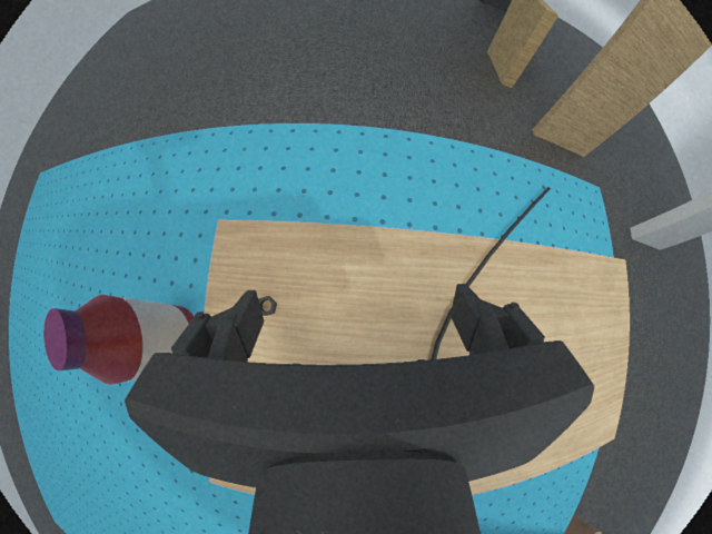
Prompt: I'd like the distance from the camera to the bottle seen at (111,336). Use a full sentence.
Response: The scene depth at the bottle seen at (111,336) is 8.6 cm.

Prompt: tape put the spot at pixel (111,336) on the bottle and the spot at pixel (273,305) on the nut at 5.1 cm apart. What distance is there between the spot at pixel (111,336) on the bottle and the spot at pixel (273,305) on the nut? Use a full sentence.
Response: Between the spot at pixel (111,336) on the bottle and the spot at pixel (273,305) on the nut, the distance is 5.1 cm.

